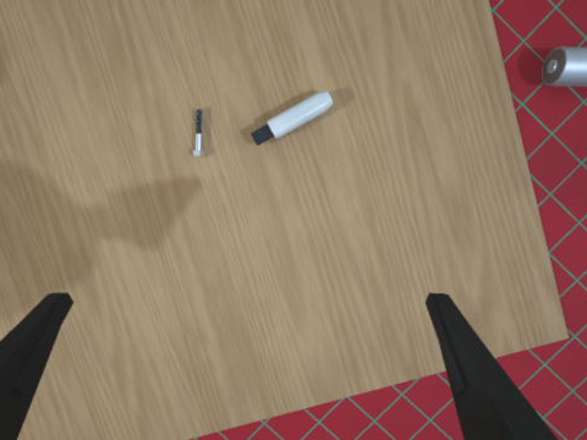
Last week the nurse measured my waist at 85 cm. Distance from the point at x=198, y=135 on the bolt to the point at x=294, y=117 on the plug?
about 6 cm
